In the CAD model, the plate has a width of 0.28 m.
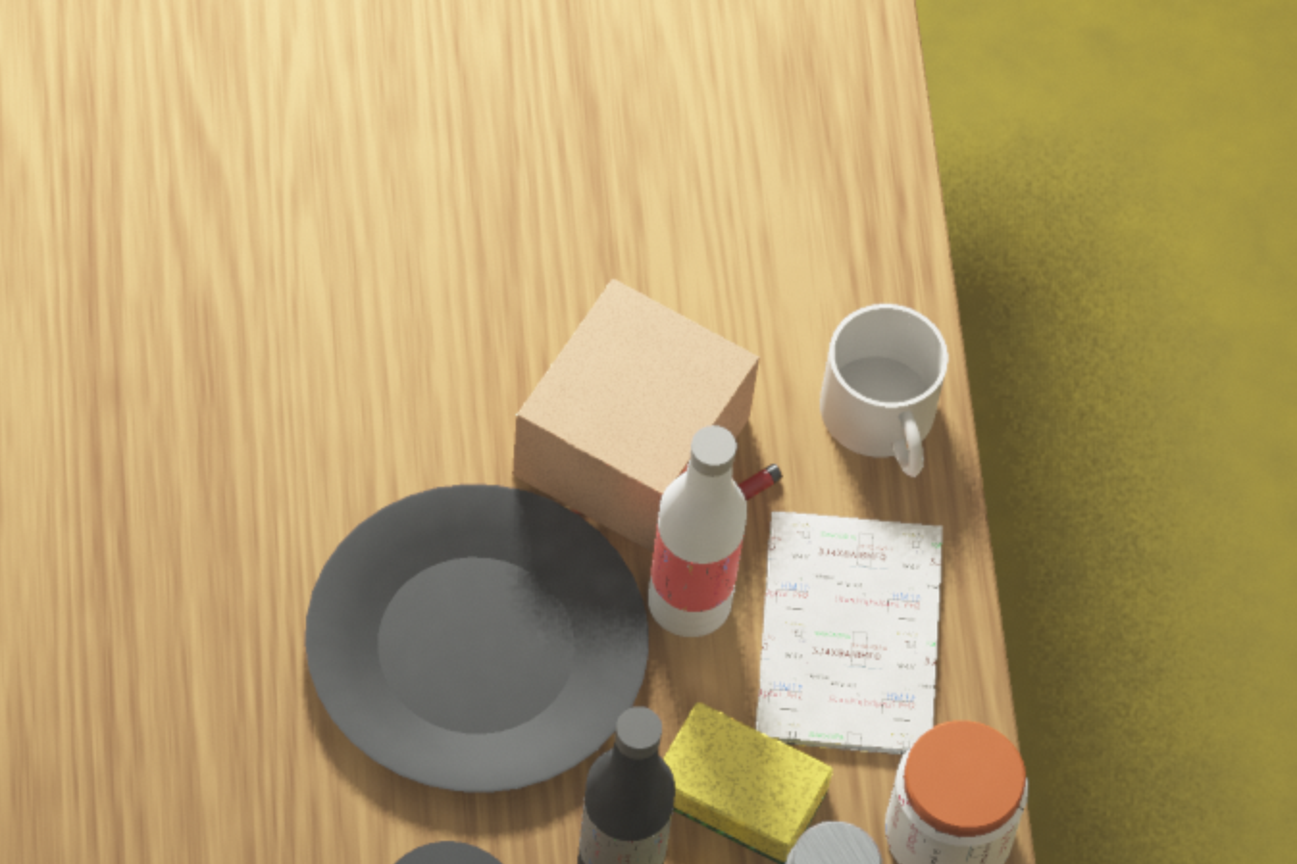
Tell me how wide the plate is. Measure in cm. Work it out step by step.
Real span = 28.0 cm (given)
So the width is 28.0 cm.
